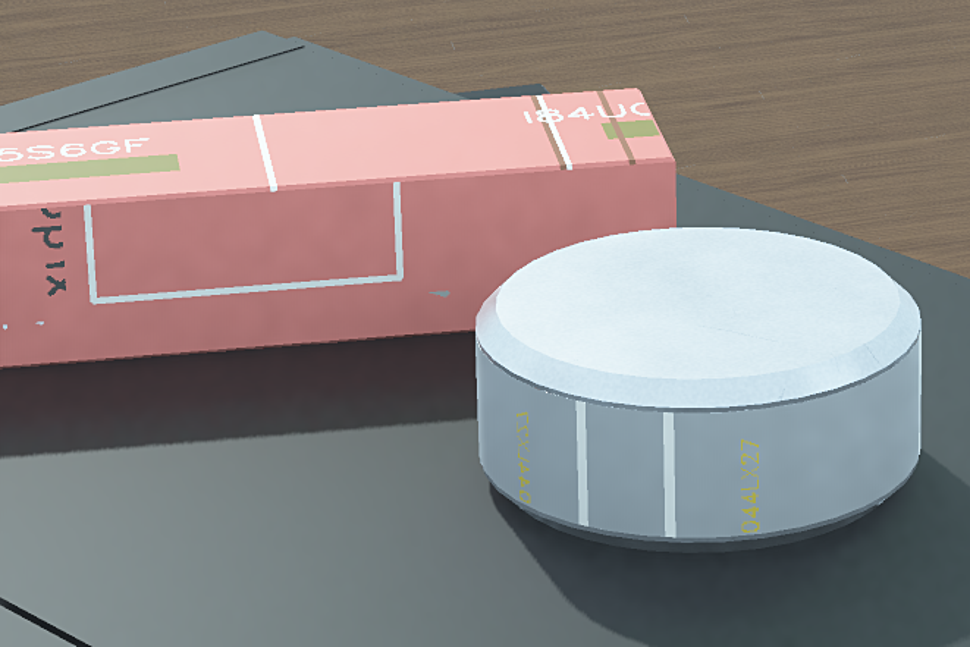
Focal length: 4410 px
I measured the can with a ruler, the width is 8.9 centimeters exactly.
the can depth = 85.4 centimeters
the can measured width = 8.9 centimeters
